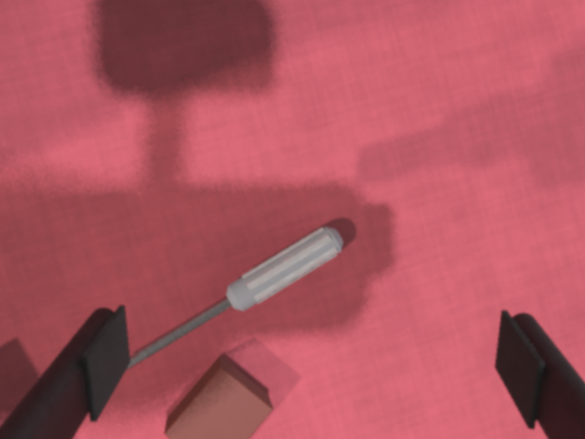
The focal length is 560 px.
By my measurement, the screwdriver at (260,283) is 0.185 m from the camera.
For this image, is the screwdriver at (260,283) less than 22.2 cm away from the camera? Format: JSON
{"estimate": true}
